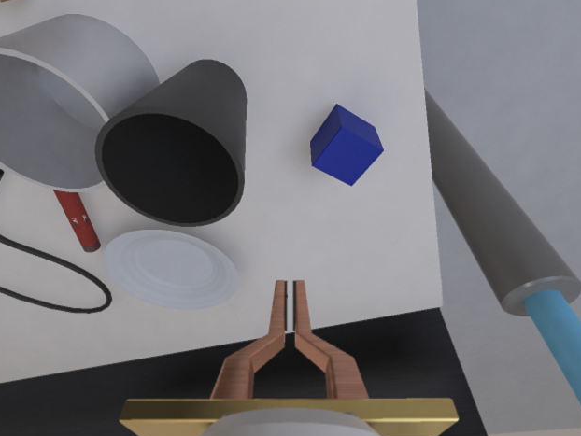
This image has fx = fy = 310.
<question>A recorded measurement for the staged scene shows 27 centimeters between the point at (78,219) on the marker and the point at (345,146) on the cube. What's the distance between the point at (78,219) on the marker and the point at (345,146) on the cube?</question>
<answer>27 centimeters.</answer>
